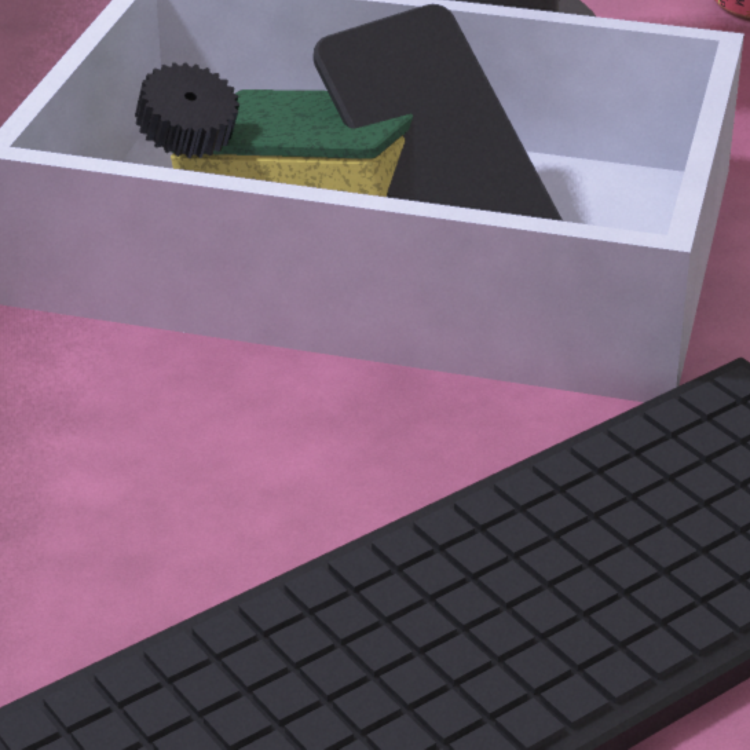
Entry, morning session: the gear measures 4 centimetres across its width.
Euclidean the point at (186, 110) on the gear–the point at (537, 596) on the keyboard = 28 centimetres
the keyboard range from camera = 65 centimetres
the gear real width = 4 centimetres
